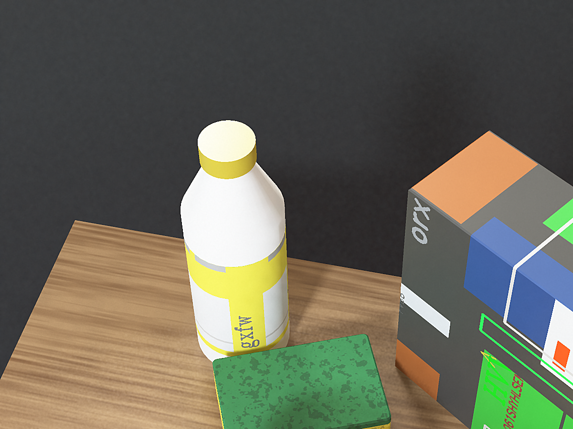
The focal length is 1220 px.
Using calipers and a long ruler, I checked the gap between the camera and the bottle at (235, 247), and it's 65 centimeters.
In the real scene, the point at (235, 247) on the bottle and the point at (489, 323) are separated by 13.9 centimeters, point to point.
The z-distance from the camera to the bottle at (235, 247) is 65 centimeters.
